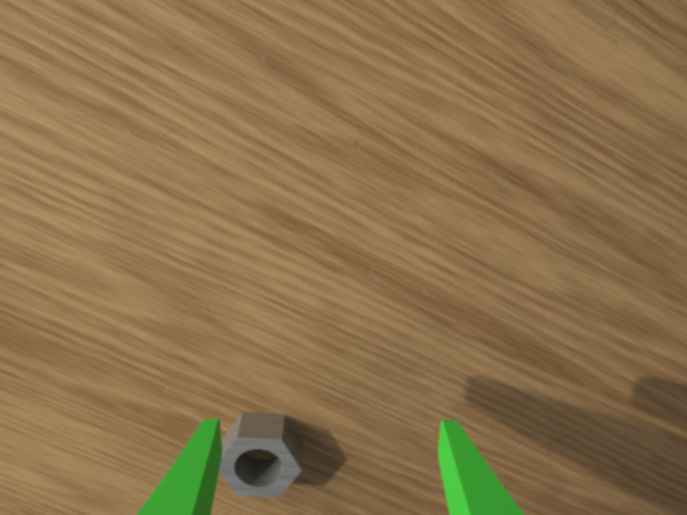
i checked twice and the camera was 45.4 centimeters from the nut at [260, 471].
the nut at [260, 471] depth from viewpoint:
45.4 centimeters
